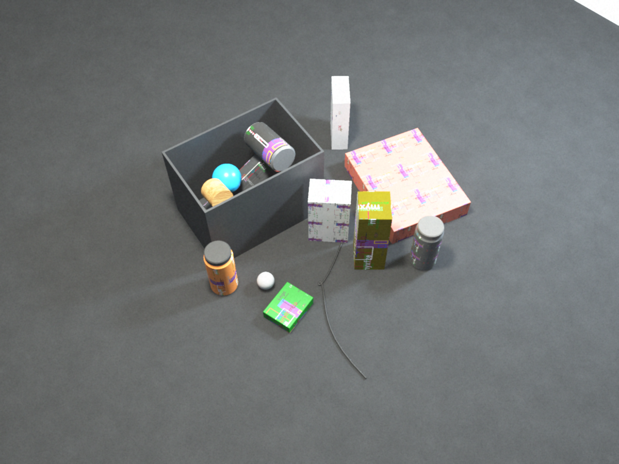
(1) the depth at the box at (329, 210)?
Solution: 1.56 m.
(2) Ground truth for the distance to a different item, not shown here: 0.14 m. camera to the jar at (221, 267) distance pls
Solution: 1.48 m.
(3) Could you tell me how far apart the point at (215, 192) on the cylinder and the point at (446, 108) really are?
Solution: 0.75 m.
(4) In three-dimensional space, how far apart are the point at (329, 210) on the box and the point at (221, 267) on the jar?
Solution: 0.28 m.
